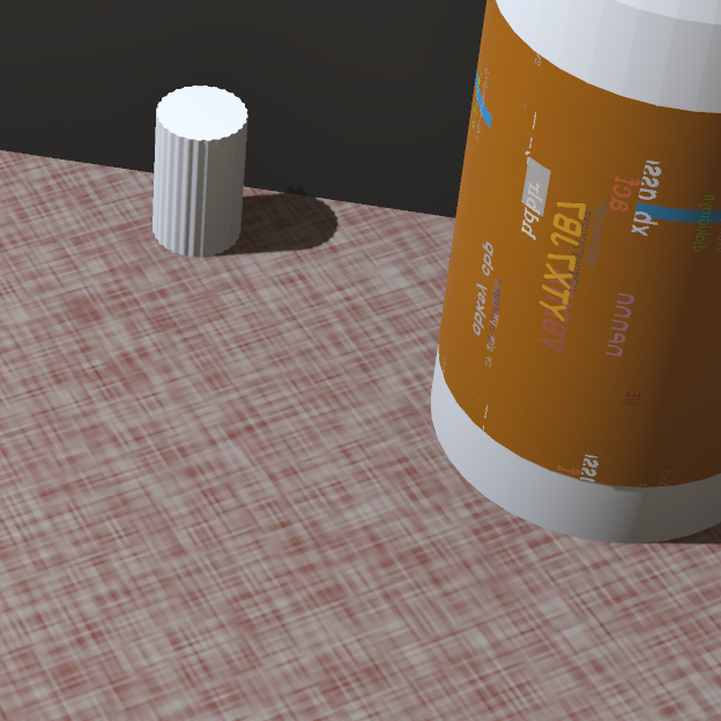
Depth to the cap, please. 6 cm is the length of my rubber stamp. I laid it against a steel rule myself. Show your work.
Physical size: about 3.6 cm
Opposite edges: (196, 256), (203, 86)
Size in pixels = sqrt((203 - 196)^2 + (256 - 86)^2) = 170 px
Focal length: about 2310 px
Depth = focal length * physical size / size in pixels = 2310 * 3.6 / 170 = 48.9 cm
